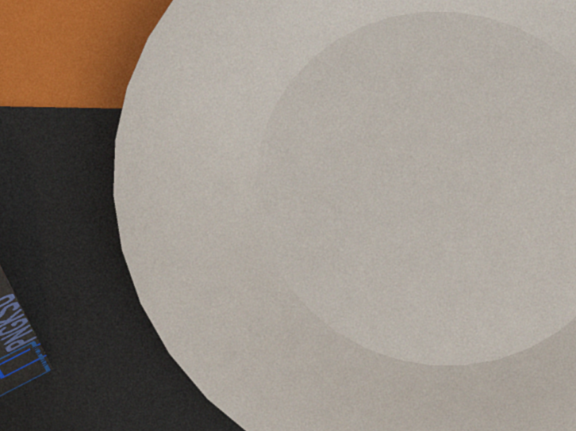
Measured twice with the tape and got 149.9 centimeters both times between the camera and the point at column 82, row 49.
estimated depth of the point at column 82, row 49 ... 149.9 centimeters
